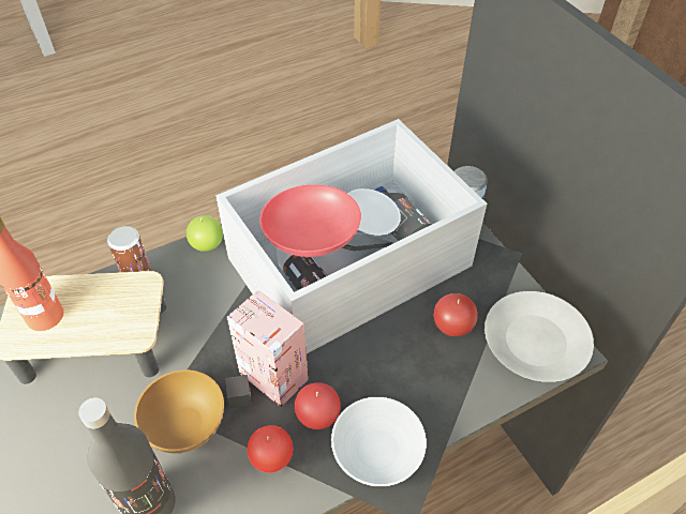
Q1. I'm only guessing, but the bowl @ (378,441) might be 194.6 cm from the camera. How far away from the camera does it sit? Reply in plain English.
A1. I'd estimate 107.1 cm.

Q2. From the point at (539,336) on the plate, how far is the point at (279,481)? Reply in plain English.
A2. Around 50.6 cm.

